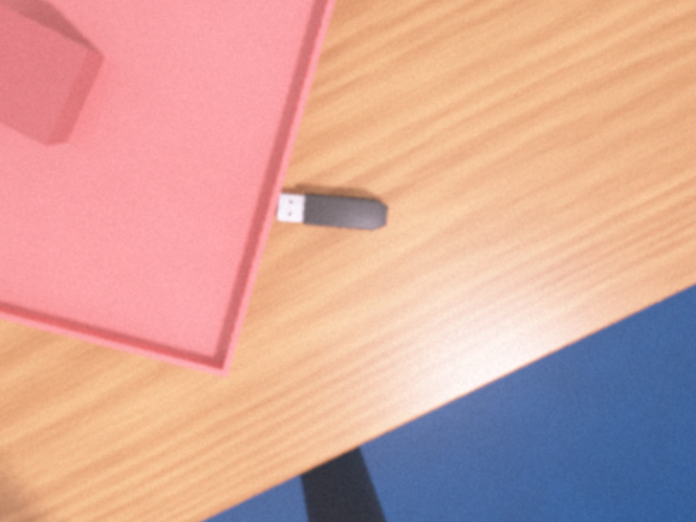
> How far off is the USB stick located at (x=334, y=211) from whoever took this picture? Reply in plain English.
It's 15in away.
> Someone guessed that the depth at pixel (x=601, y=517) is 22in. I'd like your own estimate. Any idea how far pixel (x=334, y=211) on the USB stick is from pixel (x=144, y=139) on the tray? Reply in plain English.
Close to 4in.
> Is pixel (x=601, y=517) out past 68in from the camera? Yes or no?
No
